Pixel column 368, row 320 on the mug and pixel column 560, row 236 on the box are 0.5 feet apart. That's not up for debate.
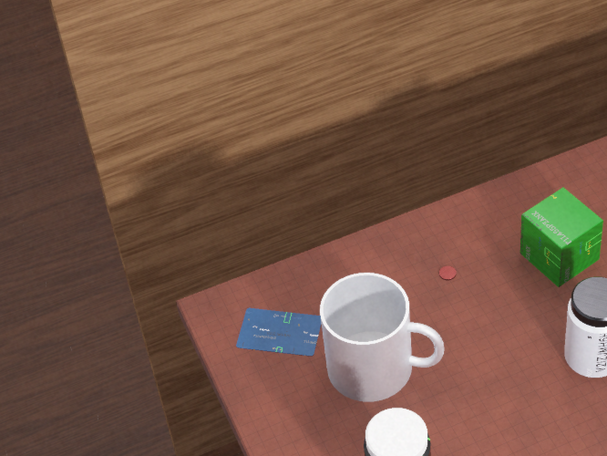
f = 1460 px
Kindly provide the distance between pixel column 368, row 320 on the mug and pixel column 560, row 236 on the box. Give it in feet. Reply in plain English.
No need to estimate: it's 0.5 feet.

